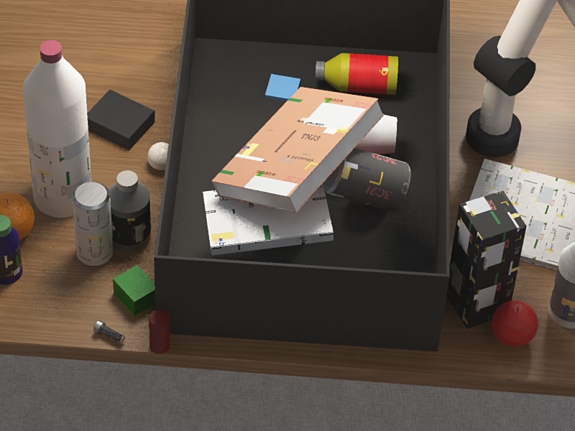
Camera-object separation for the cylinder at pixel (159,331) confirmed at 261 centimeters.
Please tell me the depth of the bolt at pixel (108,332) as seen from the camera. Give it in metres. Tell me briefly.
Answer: 2.65 metres.
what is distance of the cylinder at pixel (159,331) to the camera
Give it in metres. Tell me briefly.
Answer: The depth is 2.61 metres.
